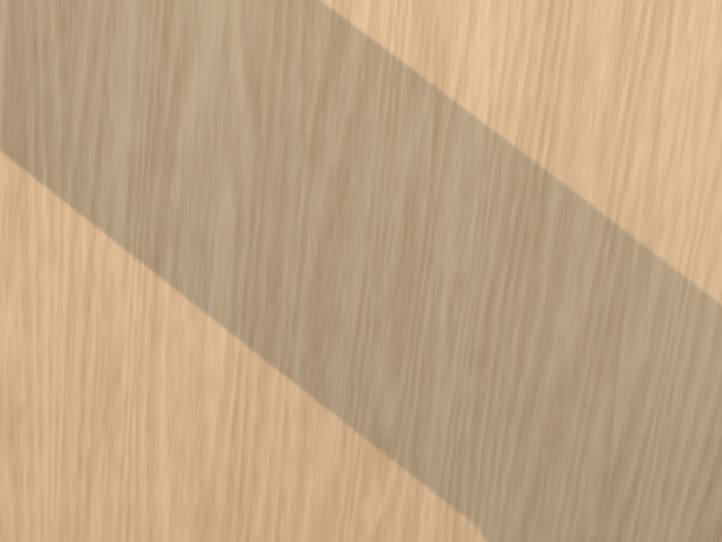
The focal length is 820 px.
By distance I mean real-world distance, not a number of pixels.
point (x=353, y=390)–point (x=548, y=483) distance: 8 cm
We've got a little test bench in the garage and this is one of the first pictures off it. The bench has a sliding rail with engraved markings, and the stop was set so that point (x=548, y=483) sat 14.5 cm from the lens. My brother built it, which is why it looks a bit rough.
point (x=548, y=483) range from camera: 14.5 cm
